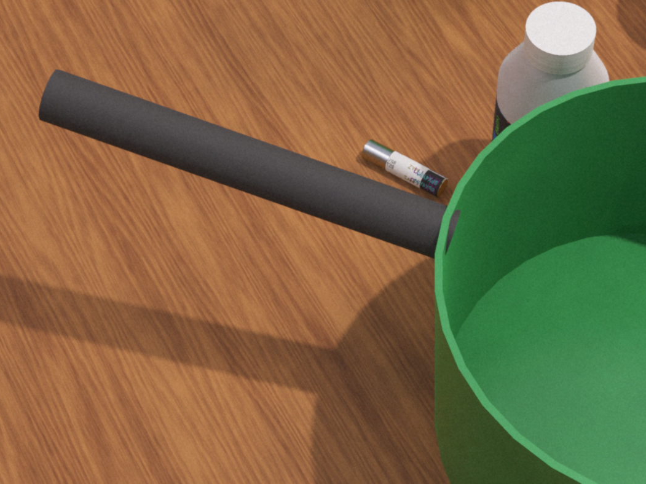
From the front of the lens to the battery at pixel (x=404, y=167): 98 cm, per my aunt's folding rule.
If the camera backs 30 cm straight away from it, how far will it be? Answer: That comes to 128 cm.
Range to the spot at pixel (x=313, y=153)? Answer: The z-distance from the camera to the spot at pixel (x=313, y=153) is 100.3 cm.
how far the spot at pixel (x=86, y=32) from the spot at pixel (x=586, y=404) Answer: The vector from the spot at pixel (x=86, y=32) to the spot at pixel (x=586, y=404) has a length of 41.5 cm.
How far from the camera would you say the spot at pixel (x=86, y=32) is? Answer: Seen from the camera, the spot at pixel (x=86, y=32) lies at a depth of 106.3 cm.
